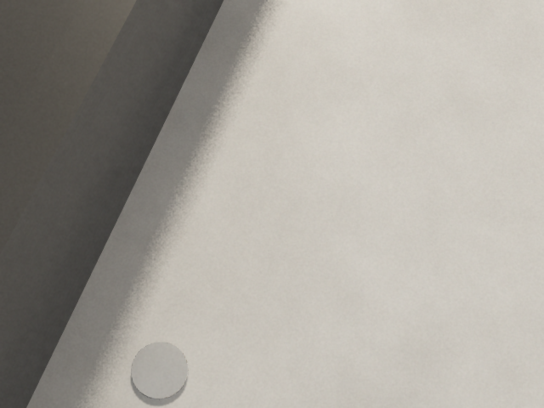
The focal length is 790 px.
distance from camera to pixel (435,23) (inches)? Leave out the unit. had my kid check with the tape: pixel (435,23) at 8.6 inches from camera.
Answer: 8.6
